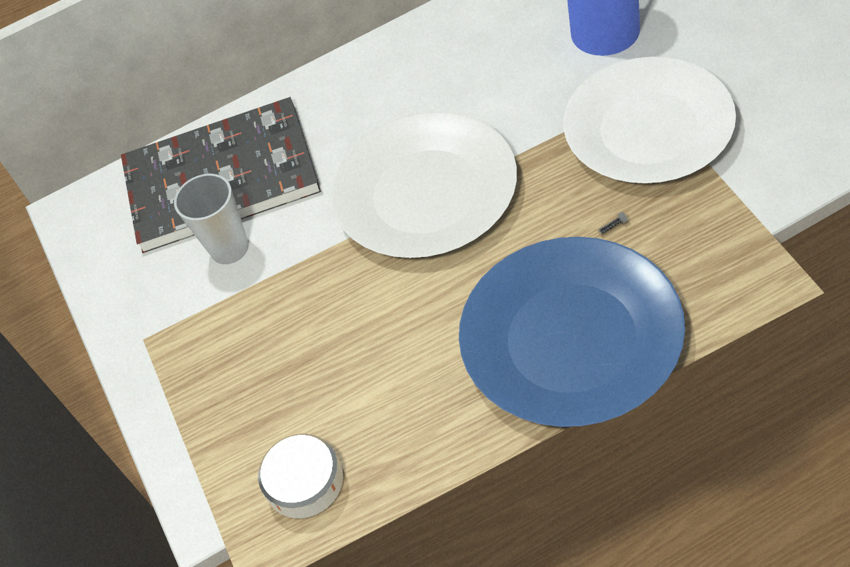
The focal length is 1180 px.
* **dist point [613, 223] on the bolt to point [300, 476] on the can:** 0.46 m.
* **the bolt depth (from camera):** 1.36 m.
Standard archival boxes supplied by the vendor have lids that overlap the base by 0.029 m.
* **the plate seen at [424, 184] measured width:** 0.23 m.
